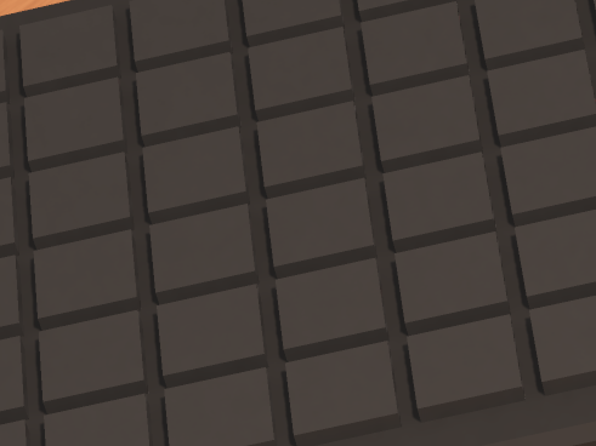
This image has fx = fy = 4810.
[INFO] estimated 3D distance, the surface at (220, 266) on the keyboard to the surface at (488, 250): 0.043 metres
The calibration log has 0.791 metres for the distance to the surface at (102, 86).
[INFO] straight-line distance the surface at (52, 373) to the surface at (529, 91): 0.09 metres
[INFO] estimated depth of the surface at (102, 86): 0.791 metres
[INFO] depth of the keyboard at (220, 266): 0.753 metres
